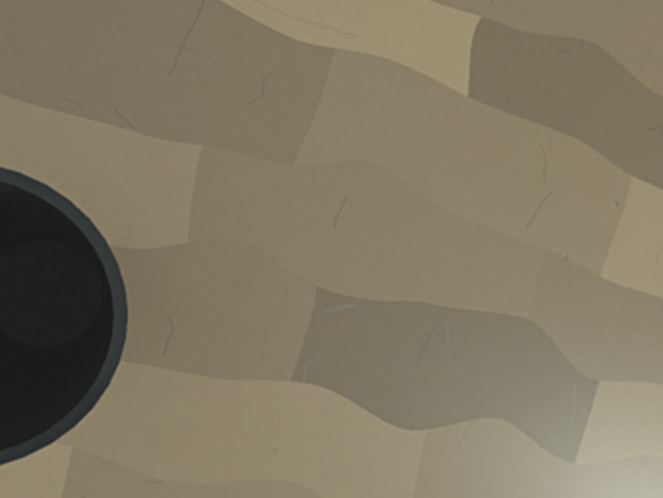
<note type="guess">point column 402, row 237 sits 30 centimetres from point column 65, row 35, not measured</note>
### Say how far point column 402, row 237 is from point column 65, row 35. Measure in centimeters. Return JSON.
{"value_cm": 15.7}

